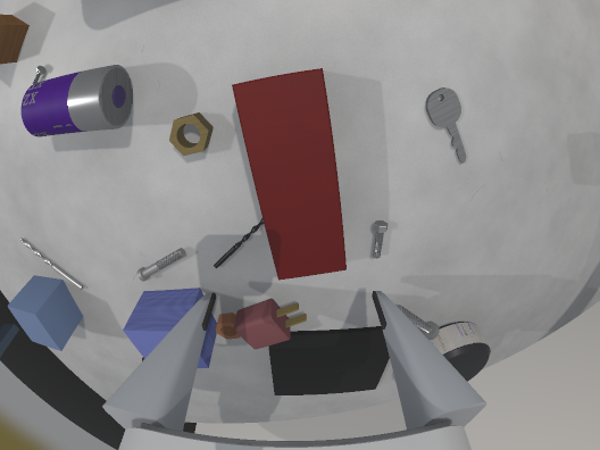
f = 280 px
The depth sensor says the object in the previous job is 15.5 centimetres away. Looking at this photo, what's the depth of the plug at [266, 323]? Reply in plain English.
Maybe 17.9 centimetres.
